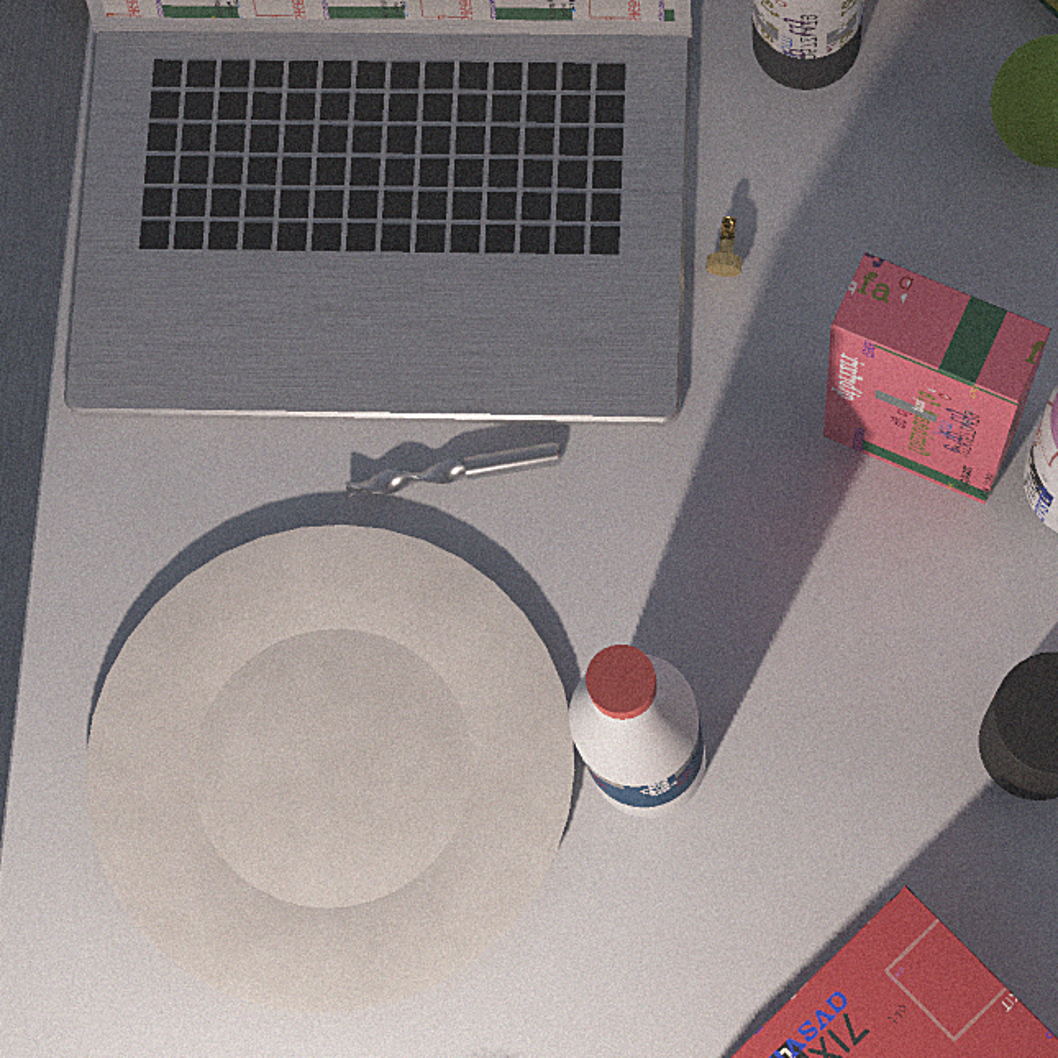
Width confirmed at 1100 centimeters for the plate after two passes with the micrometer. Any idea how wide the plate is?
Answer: 1100 centimeters can't be right. It looks like about 25.4 centimeters.
